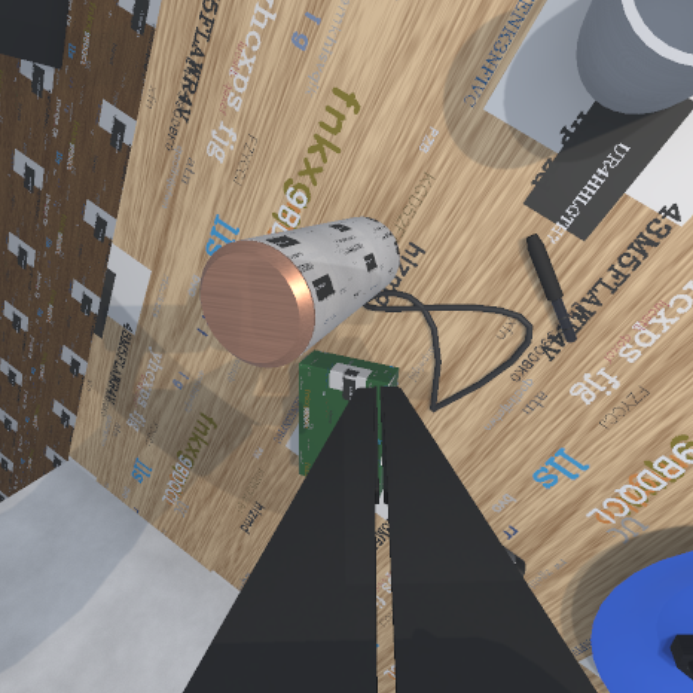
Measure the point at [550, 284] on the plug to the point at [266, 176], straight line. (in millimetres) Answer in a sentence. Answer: A straight line from the point at [550, 284] on the plug to the point at [266, 176] would be 205 mm long.
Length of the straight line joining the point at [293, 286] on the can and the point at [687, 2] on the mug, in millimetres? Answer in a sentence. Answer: A straight line from the point at [293, 286] on the can to the point at [687, 2] on the mug would be 223 mm long.
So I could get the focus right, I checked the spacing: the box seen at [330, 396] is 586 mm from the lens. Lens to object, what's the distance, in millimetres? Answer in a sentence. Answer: The distance from the camera to the box seen at [330, 396] is 586 mm.
